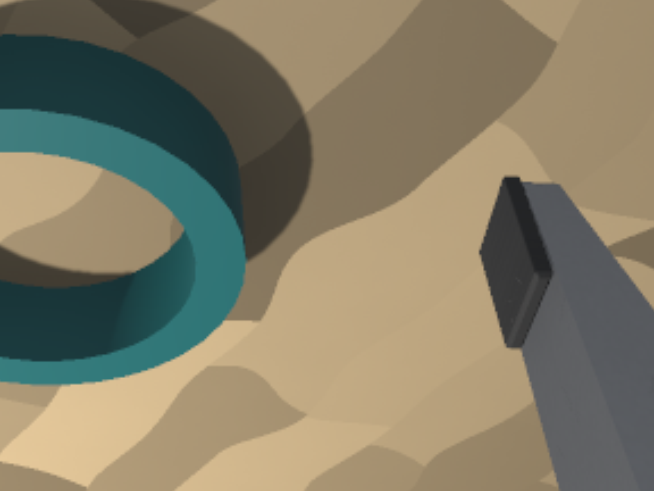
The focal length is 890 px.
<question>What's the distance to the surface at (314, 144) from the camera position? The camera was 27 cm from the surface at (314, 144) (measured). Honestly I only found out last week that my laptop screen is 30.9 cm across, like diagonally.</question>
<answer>27 cm</answer>
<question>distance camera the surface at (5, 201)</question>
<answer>27.3 cm</answer>
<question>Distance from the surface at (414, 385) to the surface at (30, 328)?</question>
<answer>16.3 cm</answer>
